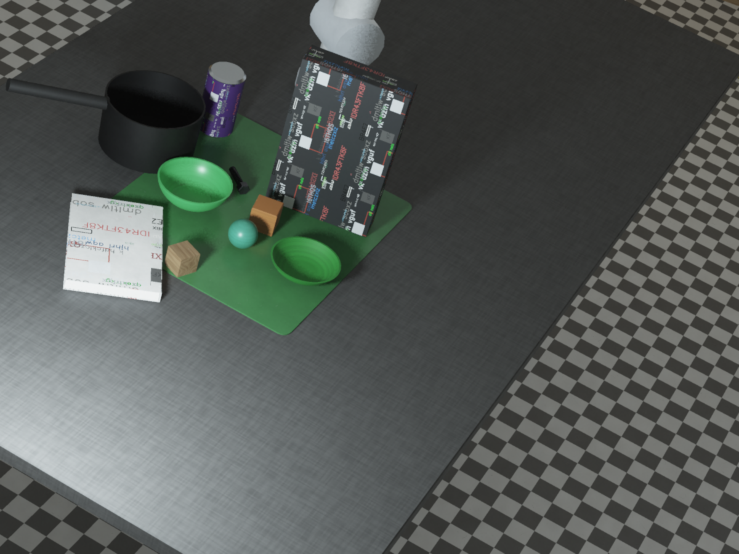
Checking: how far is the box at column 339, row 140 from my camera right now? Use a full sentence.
Relative to the camera, the box at column 339, row 140 sits at a depth of 2.81 metres.
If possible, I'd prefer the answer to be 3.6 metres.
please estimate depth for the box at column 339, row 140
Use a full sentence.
The box at column 339, row 140 has a depth from the camera of 2.81 metres.
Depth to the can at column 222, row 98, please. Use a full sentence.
The distance between the lens and the can at column 222, row 98 is 2.96 metres.
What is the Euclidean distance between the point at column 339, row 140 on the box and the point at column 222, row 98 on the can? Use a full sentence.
A straight line from the point at column 339, row 140 on the box to the point at column 222, row 98 on the can would be 0.27 metres long.
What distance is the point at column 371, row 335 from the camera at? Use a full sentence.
The depth of the point at column 371, row 335 is 2.71 metres.
